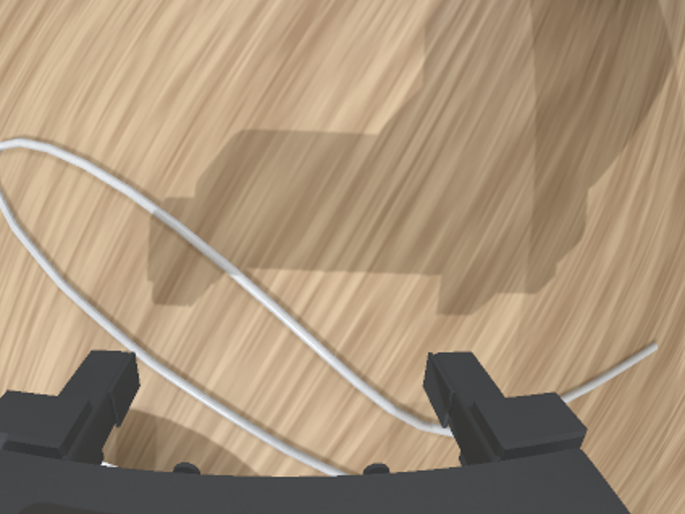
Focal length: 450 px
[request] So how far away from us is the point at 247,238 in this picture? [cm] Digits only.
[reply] 15.2
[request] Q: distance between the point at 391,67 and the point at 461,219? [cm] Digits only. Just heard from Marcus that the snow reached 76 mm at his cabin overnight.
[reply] 5.9
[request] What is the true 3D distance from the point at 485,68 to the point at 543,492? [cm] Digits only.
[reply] 14.3
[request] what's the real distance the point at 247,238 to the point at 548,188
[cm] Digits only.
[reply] 11.3
